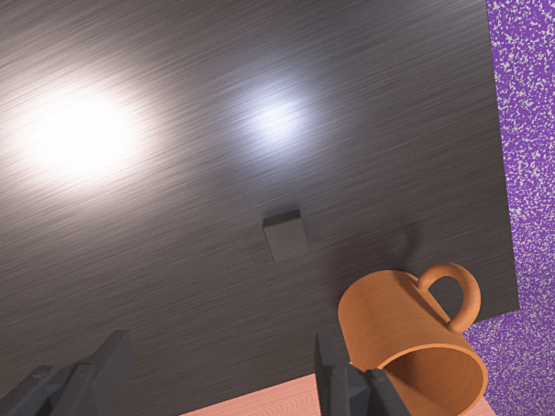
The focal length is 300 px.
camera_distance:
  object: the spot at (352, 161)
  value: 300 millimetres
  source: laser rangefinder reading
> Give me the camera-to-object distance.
300 millimetres.
